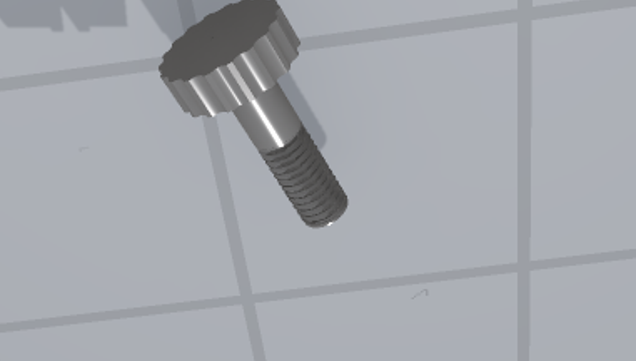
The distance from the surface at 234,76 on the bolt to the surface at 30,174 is 49mm.
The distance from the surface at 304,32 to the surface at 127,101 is 30mm.
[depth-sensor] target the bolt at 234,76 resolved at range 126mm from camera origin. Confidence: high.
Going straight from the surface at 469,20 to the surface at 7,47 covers 74mm.
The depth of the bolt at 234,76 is 126mm.
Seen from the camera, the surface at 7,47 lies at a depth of 144mm.
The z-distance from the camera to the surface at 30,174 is 158mm.
